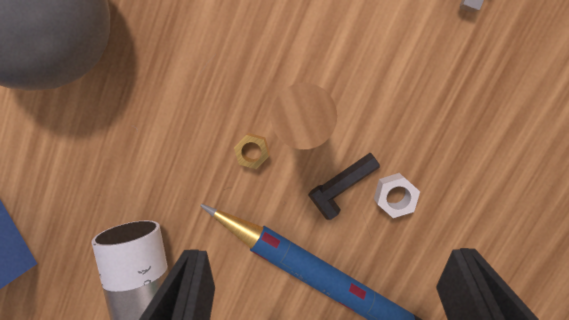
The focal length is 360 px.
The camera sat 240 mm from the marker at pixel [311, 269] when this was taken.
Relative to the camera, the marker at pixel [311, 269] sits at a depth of 240 mm.
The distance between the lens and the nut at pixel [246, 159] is 238 mm.
